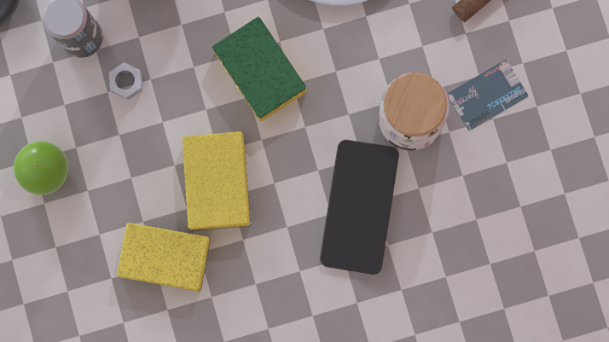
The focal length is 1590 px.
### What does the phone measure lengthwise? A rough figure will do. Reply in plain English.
The true length of the phone, not its pixel size, is 16 cm.

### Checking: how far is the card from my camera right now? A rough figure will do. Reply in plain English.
The camera sees the card at a depth of 195 cm.

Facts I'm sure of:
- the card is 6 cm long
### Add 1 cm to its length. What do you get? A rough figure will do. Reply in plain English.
Going by the figure you gave, it's 7 cm.

